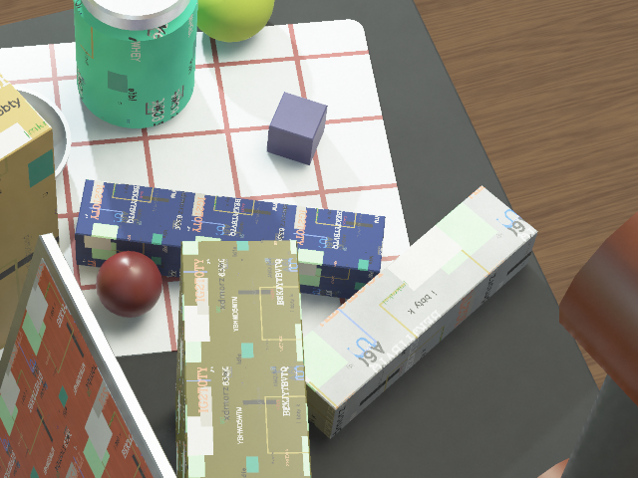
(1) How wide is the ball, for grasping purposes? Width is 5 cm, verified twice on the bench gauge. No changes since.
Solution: 5 cm.
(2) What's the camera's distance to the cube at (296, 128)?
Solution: Approx. 163 cm.
